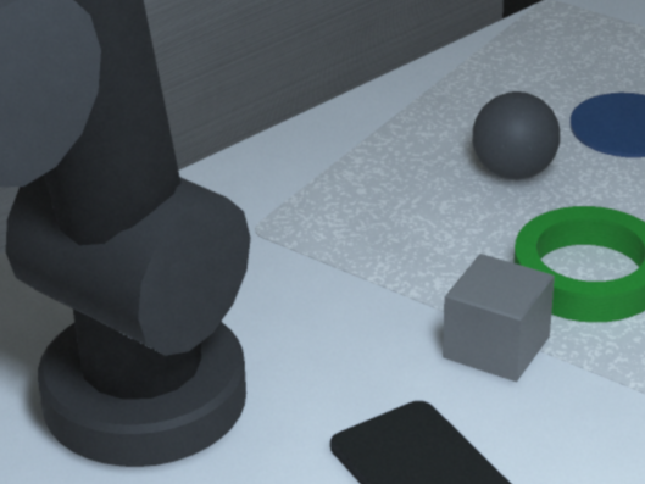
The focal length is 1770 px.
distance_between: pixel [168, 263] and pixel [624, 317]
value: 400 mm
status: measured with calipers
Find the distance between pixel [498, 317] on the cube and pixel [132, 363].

Roughly 269 mm

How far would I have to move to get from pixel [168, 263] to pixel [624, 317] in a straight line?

400 mm

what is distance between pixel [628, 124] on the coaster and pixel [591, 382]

Roughly 359 mm

